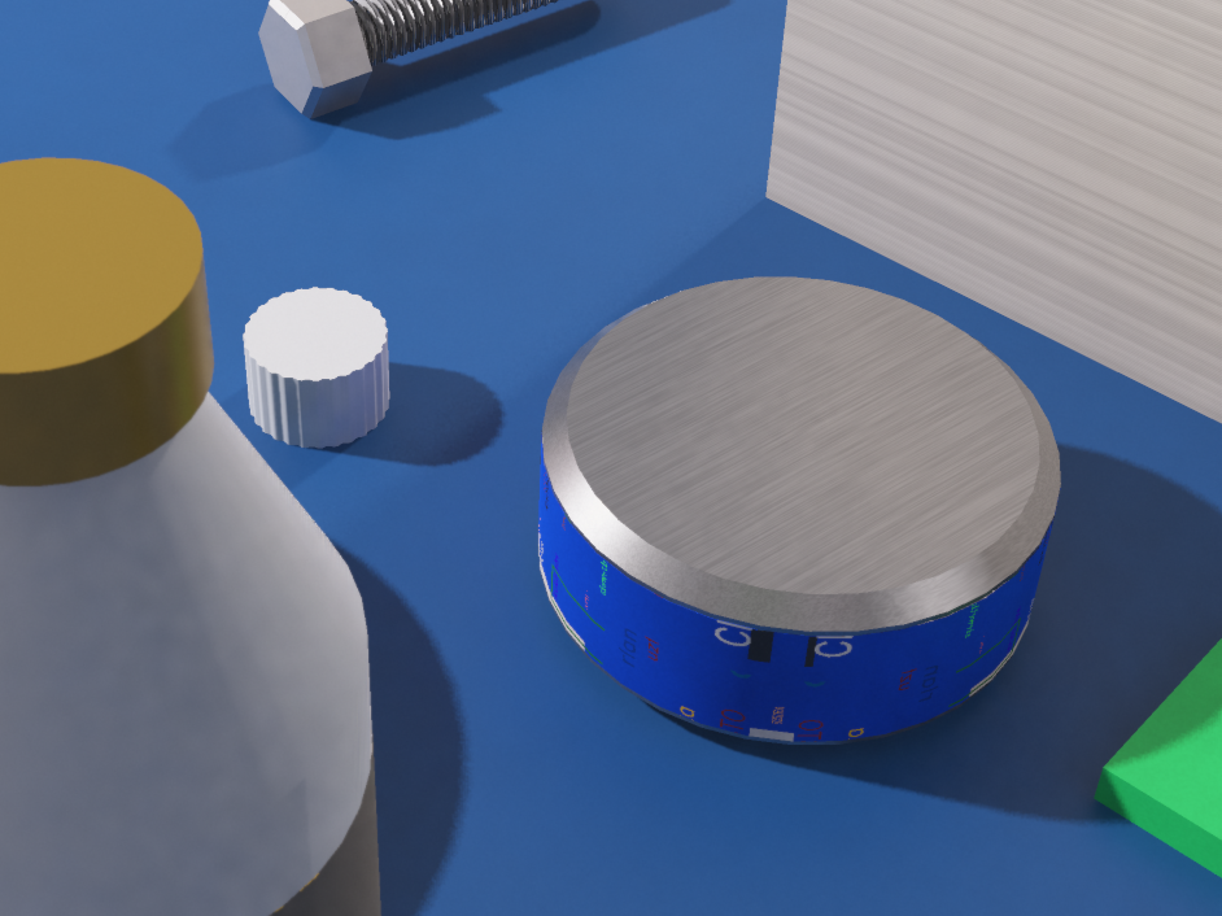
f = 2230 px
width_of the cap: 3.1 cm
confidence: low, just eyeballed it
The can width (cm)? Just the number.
8.1
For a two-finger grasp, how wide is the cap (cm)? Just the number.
2.6
